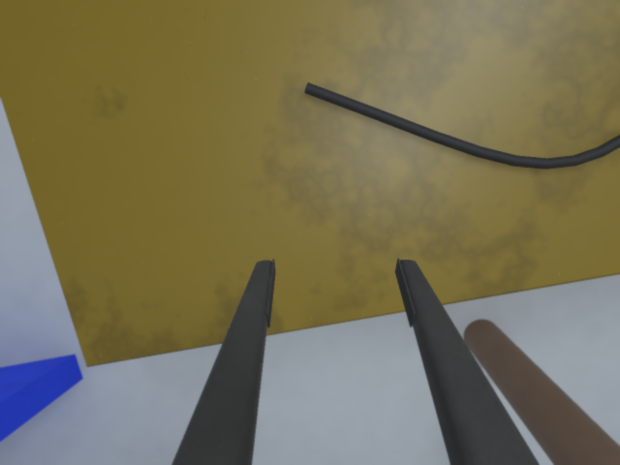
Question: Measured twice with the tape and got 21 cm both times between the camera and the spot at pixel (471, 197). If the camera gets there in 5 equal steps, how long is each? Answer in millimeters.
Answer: 42 mm

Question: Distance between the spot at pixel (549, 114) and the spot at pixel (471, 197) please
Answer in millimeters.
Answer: about 60 mm

